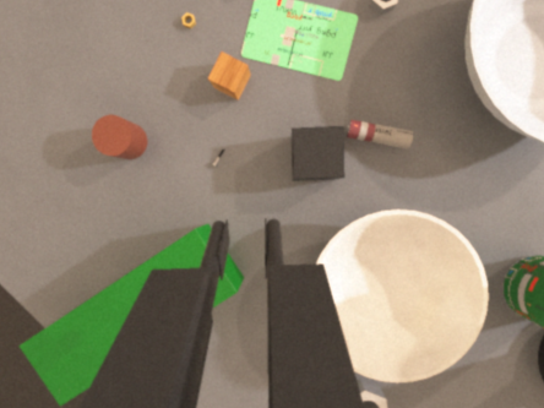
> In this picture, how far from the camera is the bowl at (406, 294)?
About 28.4 cm.
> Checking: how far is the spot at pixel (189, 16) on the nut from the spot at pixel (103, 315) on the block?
About 24.8 cm.
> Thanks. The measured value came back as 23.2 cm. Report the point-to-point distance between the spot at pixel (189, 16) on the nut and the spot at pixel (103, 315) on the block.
23.2 cm.
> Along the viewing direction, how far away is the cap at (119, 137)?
About 24.4 cm.
